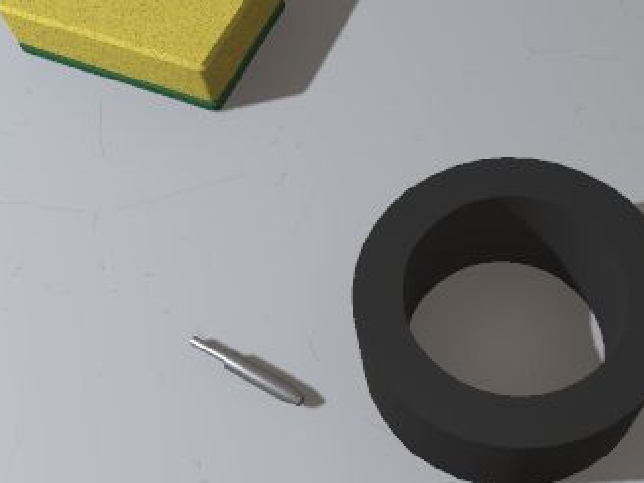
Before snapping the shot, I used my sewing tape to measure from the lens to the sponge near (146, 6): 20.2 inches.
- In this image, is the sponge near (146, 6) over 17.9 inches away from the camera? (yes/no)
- Yes
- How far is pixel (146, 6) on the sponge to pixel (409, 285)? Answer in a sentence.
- Measured point to point, pixel (146, 6) on the sponge and pixel (409, 285) are 9.4 inches apart.
